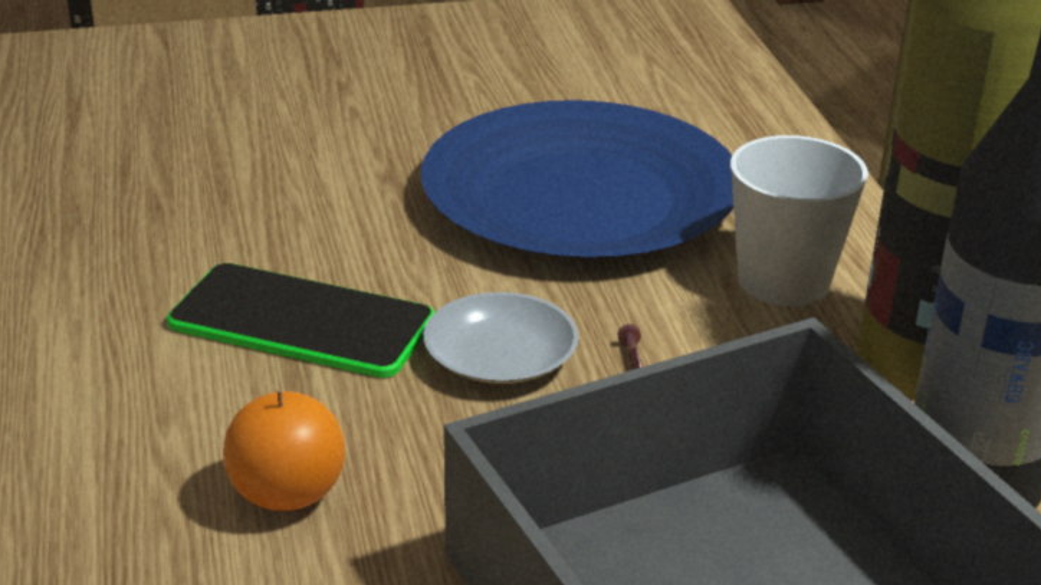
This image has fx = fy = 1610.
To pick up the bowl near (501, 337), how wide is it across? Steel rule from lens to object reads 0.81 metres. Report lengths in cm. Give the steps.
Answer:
Depth = 81.0 cm (given)
Opposite edges: (424, 337), (577, 337)
Size in pixels = 577 - 424 = 153 px
Physical size = depth × size in pixels / focal length = 81.0 × 153 / 1610 = 7.7 cm
